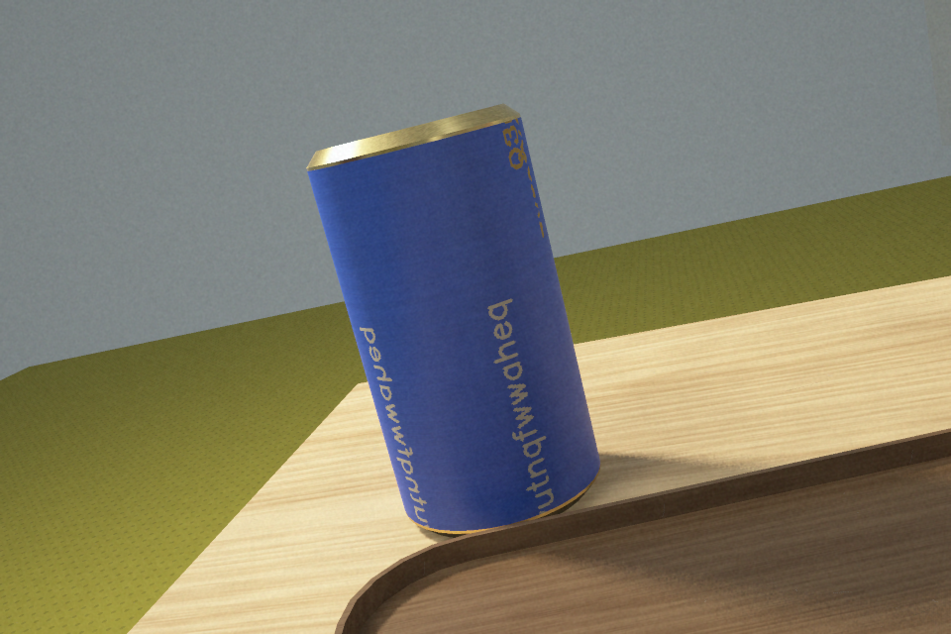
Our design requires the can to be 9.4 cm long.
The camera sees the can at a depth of 24.3 cm.
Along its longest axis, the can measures 11.7 cm.
